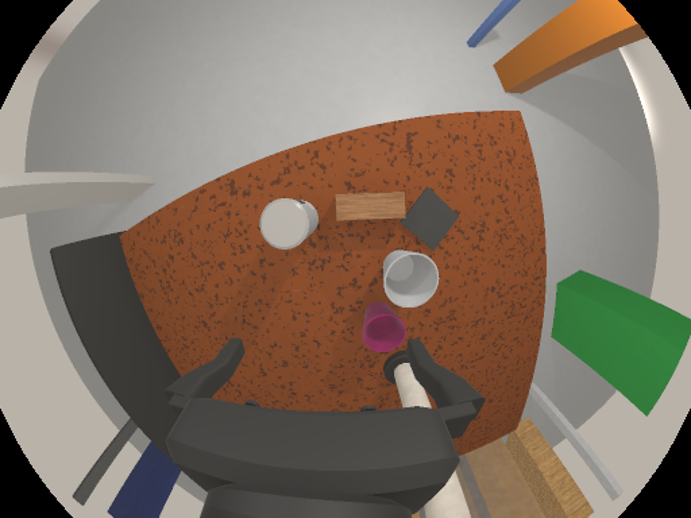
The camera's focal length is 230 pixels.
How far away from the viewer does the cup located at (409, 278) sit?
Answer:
The camera depth at the cup located at (409, 278) is 42.1 cm.
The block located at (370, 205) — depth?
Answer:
Along the camera's viewing axis, the block located at (370, 205) is 36.6 cm out.
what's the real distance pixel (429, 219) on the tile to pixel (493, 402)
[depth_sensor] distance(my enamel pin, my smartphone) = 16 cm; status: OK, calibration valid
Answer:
A straight line from pixel (429, 219) on the tile to pixel (493, 402) would be 61.7 cm long.
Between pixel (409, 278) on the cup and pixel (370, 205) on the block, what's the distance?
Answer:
A string stretched from pixel (409, 278) on the cup to pixel (370, 205) on the block would measure 15.5 cm.
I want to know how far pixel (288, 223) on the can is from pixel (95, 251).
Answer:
The 3D distance between pixel (288, 223) on the can and pixel (95, 251) comes to 50.7 cm.
